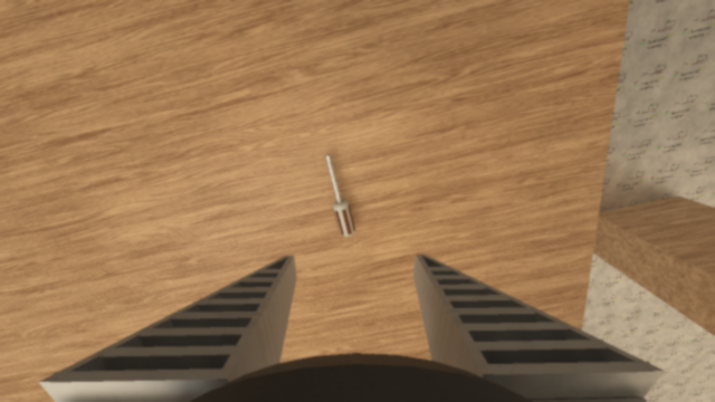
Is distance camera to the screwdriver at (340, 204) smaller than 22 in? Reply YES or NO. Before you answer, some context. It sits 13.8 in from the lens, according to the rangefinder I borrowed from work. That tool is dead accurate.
YES
